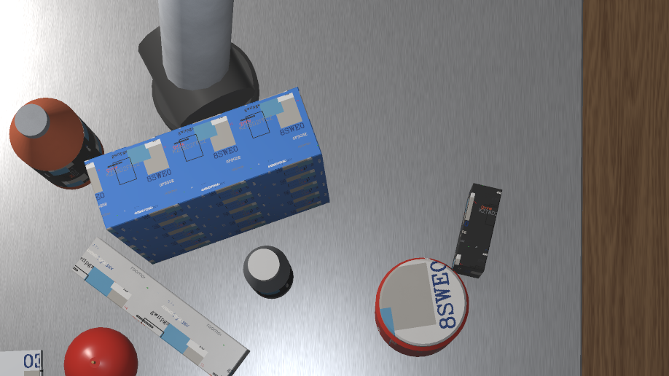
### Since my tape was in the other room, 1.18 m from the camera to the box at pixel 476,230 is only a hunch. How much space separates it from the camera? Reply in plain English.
The scene depth at the box at pixel 476,230 is 1.38 m.

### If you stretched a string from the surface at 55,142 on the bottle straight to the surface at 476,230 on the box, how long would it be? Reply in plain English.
Measured point to point, the surface at 55,142 on the bottle and the surface at 476,230 on the box are 0.41 m apart.

